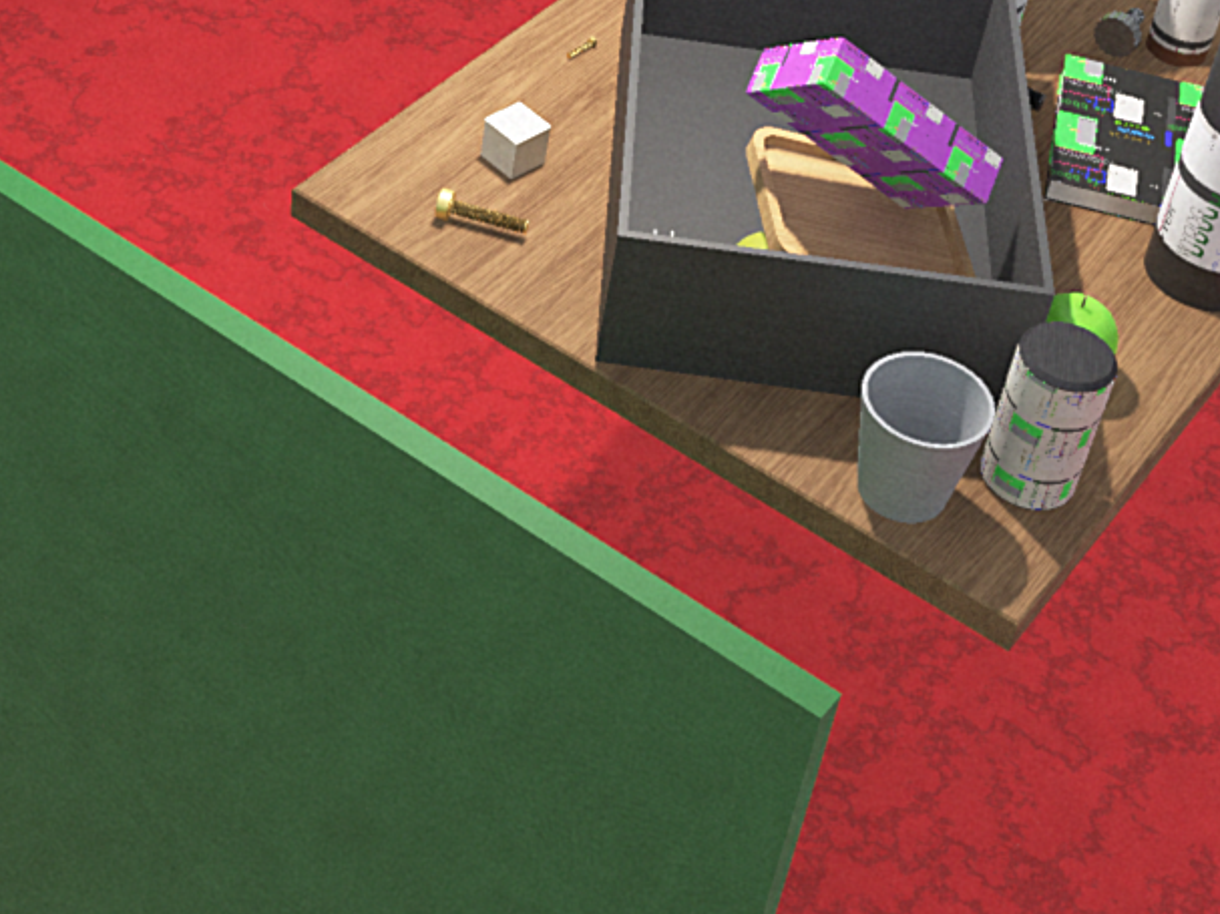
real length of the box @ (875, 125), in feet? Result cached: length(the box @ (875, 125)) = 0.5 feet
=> 0.5
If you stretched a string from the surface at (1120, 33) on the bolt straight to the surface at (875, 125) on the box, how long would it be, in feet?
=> 1.2
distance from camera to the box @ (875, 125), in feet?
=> 4.7
